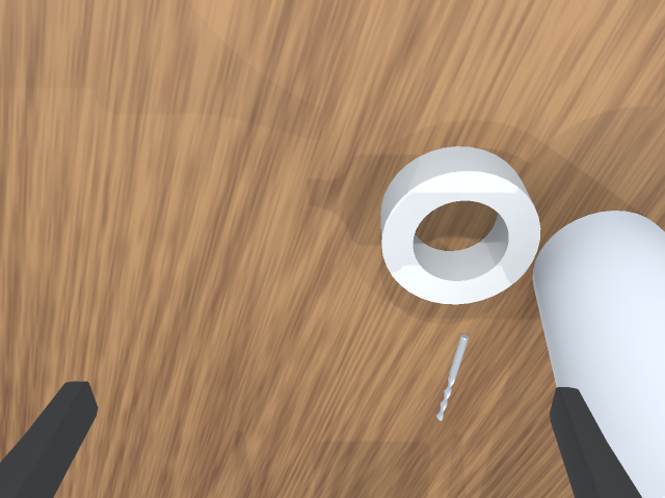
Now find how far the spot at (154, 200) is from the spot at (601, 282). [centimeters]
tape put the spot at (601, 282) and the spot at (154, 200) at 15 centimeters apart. 15 centimeters
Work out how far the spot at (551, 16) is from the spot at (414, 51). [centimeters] about 4.1 centimeters
